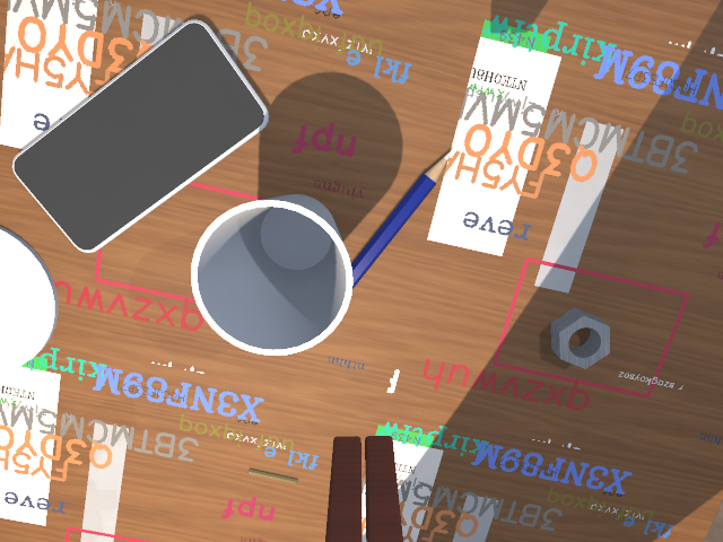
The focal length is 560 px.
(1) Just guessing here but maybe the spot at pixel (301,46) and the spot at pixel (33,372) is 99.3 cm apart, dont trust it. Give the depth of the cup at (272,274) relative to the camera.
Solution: About 33.9 cm from the camera.
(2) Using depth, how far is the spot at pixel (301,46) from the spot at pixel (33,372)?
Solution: Around 27.8 cm.
